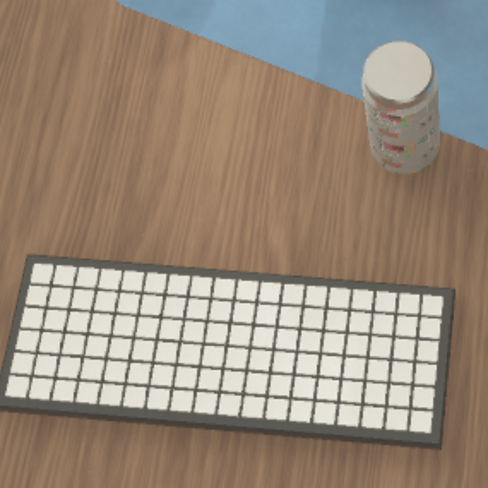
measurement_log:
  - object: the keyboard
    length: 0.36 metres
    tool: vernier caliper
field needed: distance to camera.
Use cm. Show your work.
Real span: about 36.0 cm (from the question)
Endpoints: (10, 331), (447, 369)
Span in the image = sqrt((447 - 10)^2 + (369 - 331)^2) = 439 px
Focal length: about 1540 px
Distance from the camera = focal length * real span / span in the image = 1540 * 36.0 / 439 = 126.3 cm
